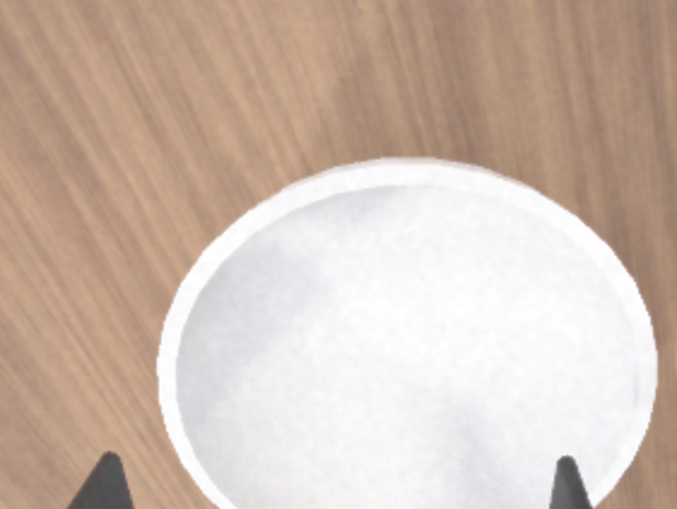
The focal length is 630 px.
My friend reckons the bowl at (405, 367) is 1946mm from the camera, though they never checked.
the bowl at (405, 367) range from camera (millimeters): 153
